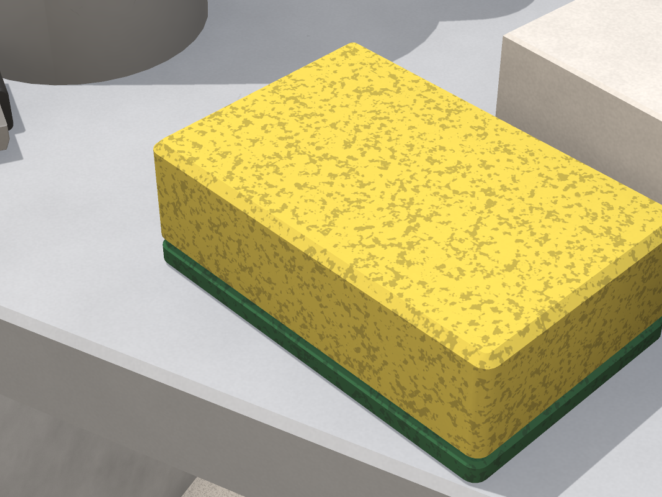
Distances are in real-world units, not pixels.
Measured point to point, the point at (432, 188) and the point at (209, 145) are 5cm apart.
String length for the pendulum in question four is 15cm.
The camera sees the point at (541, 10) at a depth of 40.7cm.
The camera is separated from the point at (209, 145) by 29.6cm.
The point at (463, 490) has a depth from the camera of 26.6cm.
